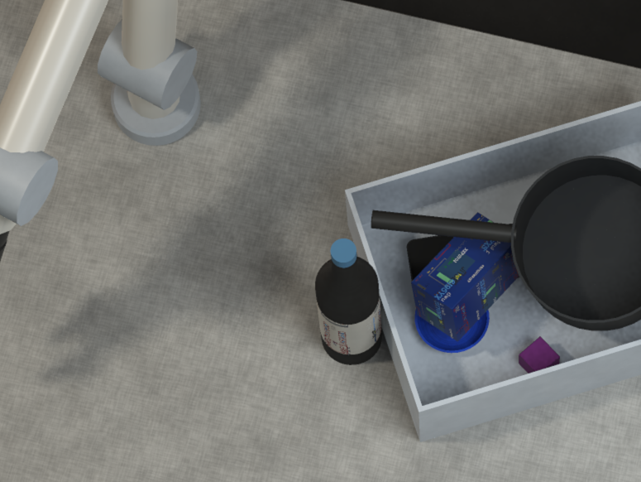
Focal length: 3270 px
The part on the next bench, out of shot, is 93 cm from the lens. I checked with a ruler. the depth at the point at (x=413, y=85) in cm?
About 419 cm.

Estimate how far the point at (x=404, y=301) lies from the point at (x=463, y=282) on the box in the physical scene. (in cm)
About 16 cm, straight-line.

